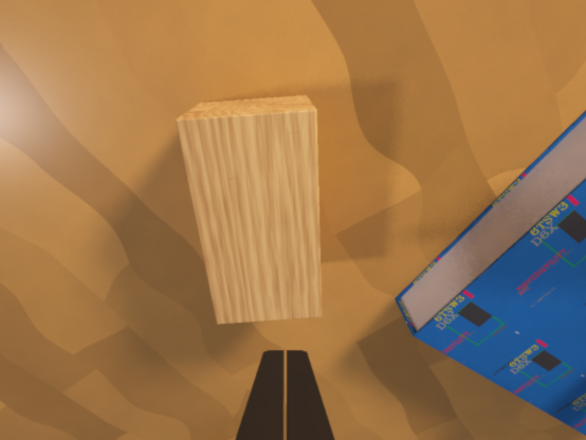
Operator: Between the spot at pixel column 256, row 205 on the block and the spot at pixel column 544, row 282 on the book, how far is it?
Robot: approx. 5.7 inches
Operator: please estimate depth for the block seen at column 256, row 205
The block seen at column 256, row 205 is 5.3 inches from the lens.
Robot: 5.3 inches
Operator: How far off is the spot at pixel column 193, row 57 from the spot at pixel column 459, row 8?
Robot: approx. 4.5 inches
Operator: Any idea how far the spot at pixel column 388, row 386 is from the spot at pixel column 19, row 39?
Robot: approx. 11.2 inches
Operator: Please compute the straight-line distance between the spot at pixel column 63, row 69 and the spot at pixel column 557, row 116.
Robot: approx. 8.9 inches
